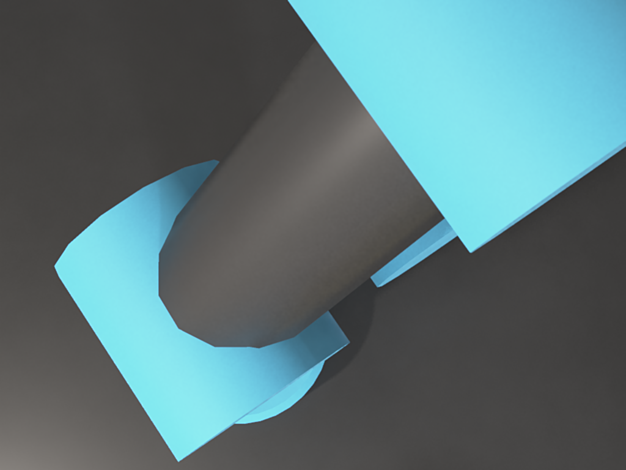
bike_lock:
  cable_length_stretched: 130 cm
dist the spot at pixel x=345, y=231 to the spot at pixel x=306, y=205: 1.2 cm.
